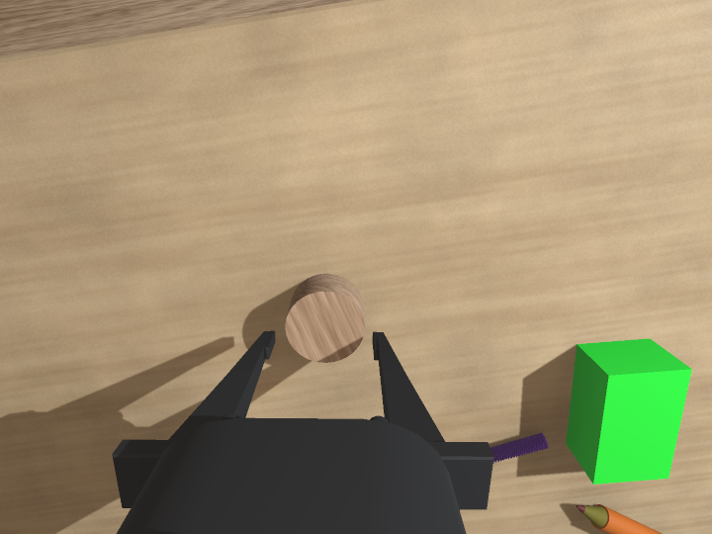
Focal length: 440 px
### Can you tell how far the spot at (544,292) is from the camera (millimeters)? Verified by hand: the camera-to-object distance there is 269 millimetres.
269 millimetres

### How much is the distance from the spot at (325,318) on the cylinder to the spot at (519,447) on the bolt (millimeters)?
around 166 millimetres

